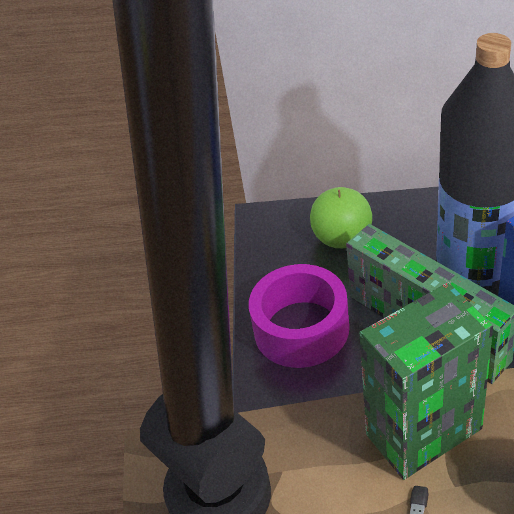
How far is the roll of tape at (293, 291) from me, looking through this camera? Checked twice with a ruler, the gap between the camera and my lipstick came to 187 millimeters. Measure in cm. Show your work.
Real size ≈ 9.8 cm
Edge pixels: (251, 321), (348, 310)
Size in pixels = √((348 − 251)² + (321 − 310)²) = 98 px
Focal length ≈ 900 px
Distance = focal length × real size ÷ size in pixels = 900 × 9.8 ÷ 98 = 90.0 cm
